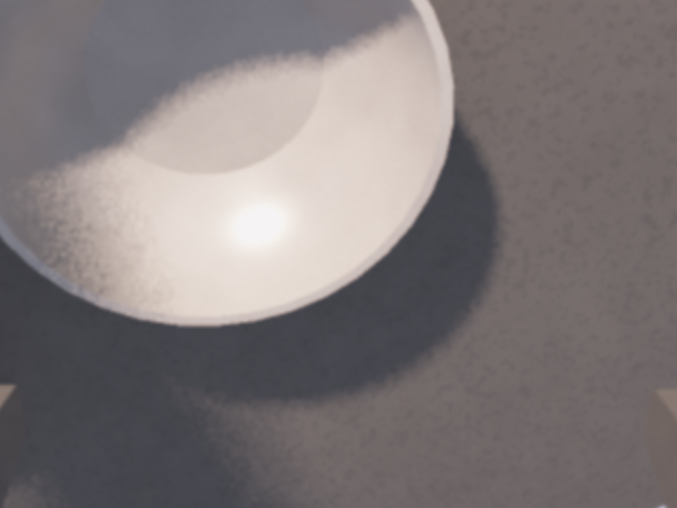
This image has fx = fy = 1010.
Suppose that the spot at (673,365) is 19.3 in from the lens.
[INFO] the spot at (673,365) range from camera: 19.3 in
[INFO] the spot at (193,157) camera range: 15 in
